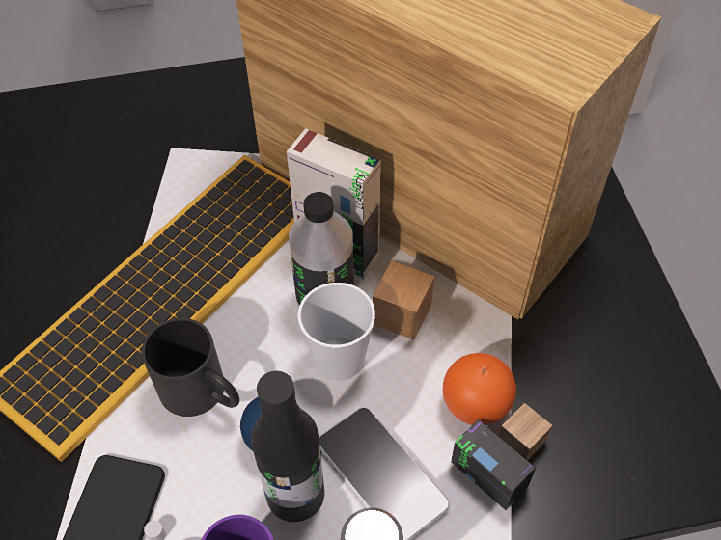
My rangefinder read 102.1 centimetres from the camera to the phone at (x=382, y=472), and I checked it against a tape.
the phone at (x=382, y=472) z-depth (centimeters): 102.1
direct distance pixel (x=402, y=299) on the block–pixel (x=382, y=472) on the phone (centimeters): 21.5
